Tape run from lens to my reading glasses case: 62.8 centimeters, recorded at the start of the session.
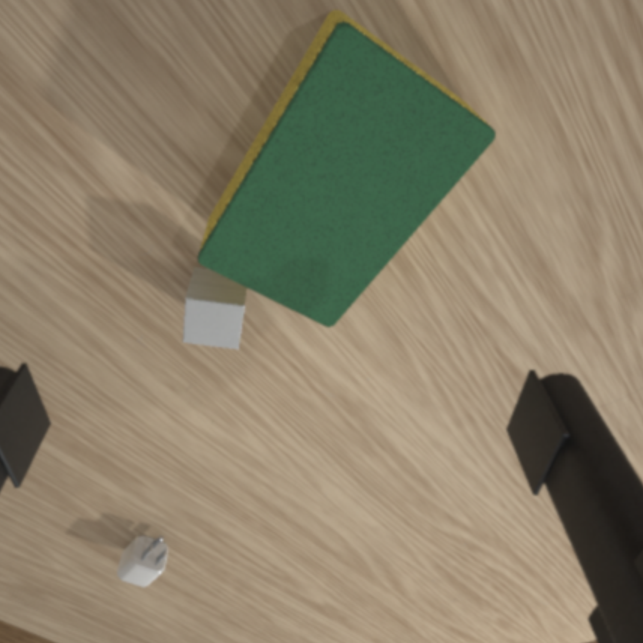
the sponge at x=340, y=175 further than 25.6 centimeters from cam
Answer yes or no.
no
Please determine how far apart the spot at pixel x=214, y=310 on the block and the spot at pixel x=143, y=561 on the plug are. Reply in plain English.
Somewhere around 27.6 centimeters.
